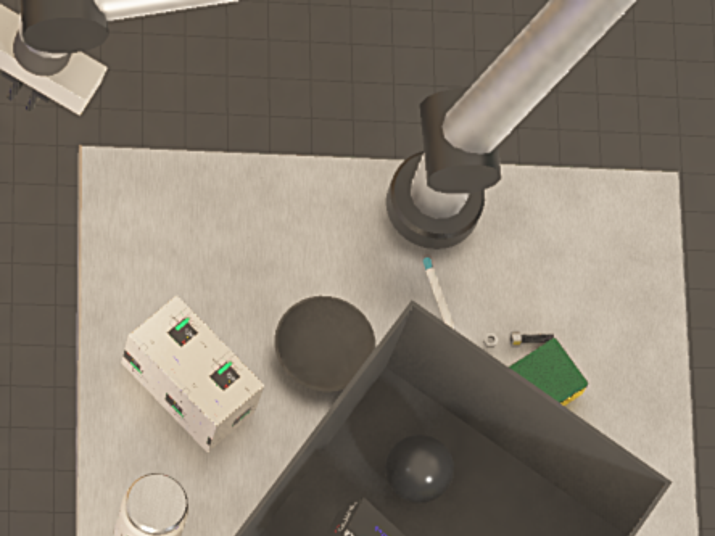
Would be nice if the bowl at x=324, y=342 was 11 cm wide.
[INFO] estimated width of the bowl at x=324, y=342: 9 cm
